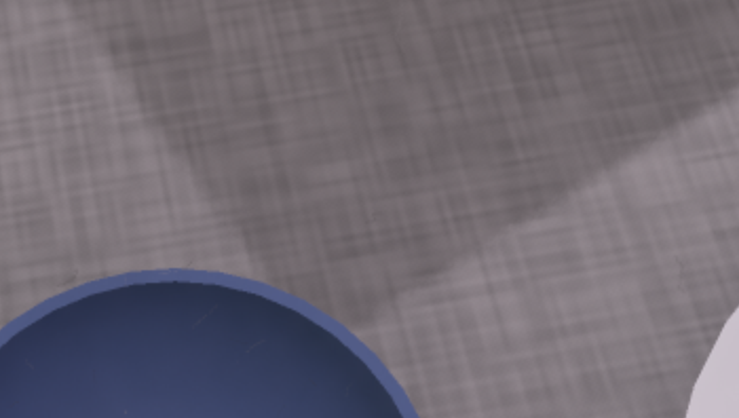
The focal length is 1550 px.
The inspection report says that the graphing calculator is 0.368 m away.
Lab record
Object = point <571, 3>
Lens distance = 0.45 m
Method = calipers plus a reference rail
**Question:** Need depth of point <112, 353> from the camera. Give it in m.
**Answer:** approx. 0.372 m

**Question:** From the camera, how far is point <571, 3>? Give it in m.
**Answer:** 0.45 m

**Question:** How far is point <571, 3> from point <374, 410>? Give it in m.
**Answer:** approx. 0.148 m

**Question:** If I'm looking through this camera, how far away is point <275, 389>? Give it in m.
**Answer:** approx. 0.375 m

